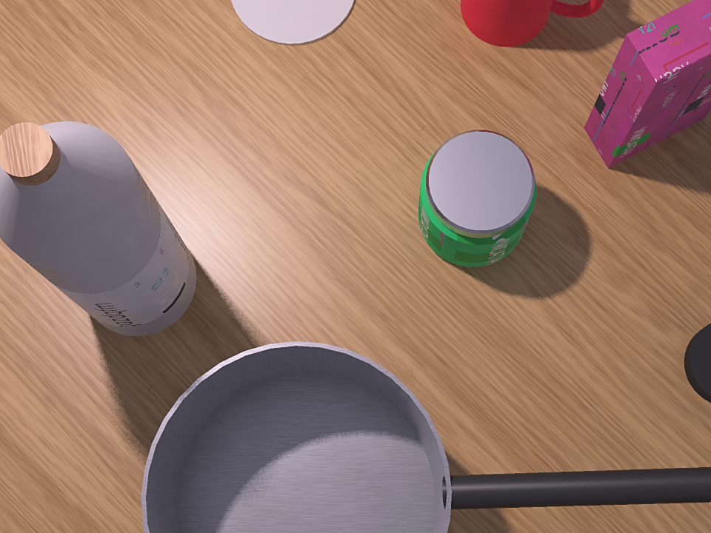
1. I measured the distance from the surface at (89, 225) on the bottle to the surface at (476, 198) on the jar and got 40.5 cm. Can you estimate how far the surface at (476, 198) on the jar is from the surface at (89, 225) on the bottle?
40.5 cm
